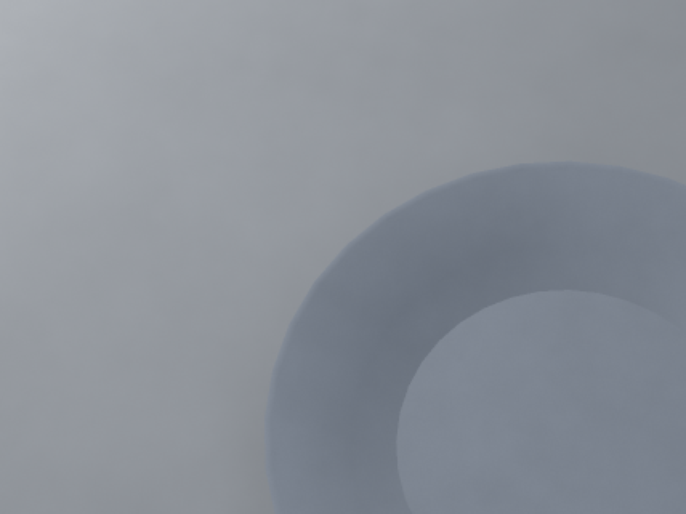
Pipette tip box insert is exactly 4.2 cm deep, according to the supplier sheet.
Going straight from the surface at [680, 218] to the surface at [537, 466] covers 12.7 cm.
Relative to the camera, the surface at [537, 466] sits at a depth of 78.1 cm.
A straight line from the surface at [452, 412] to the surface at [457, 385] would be 1.3 cm long.
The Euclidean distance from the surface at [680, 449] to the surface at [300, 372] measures 15.9 cm.
